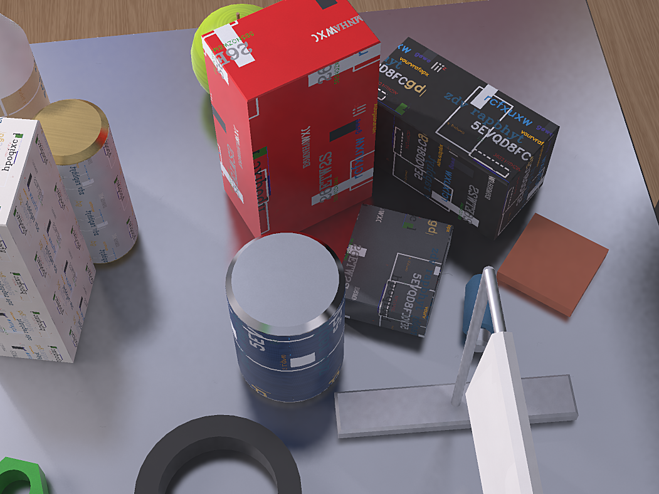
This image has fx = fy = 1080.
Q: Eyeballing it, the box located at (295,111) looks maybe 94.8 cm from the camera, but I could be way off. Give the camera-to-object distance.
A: I'd estimate 68.4 cm.
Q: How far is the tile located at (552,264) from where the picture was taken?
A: Somewhere near 78.3 cm.
